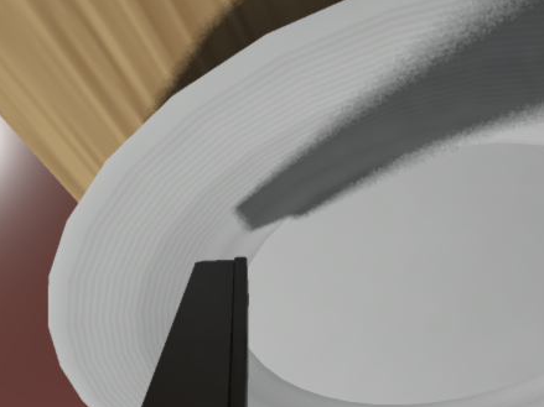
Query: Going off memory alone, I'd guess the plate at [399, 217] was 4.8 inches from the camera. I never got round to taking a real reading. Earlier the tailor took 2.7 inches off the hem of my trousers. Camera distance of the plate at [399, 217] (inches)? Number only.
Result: 4
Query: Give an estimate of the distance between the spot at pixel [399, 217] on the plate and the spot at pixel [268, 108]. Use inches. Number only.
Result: 1.7
